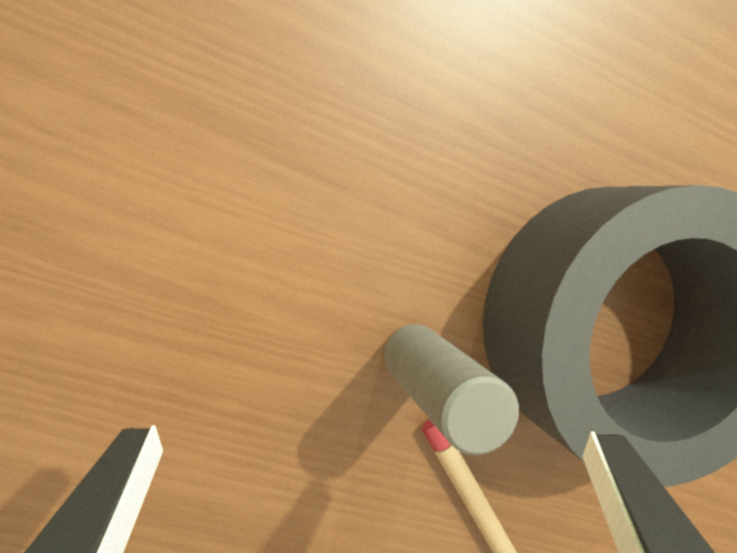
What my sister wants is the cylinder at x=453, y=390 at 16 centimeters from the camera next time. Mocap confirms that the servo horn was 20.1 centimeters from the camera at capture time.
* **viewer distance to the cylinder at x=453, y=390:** 16.1 centimeters.
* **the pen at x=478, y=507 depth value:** 23.7 centimeters.
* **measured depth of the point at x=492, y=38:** 21.8 centimeters.
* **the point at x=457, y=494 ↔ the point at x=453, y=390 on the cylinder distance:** 10.6 centimeters.
